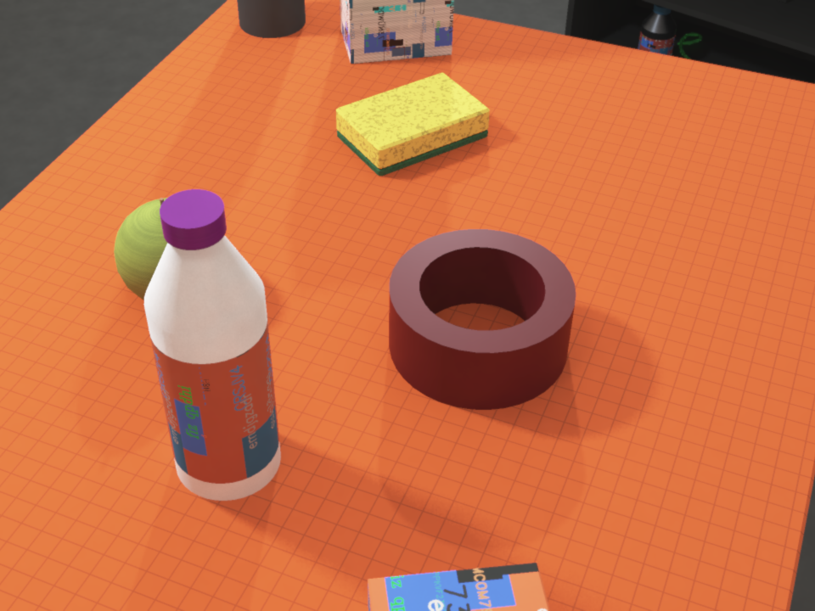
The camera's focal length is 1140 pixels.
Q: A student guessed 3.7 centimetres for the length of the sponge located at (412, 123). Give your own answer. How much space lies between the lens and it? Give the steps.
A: Physical span ≈ 10.7 cm
Edges: (348, 146), (478, 101)
Apparent span = √((478 - 348)² + (146 - 101)²) = 138 px
Depth = focal length · physical span / apparent span = 1140 · 10.7 / 138 = 88.4 cm
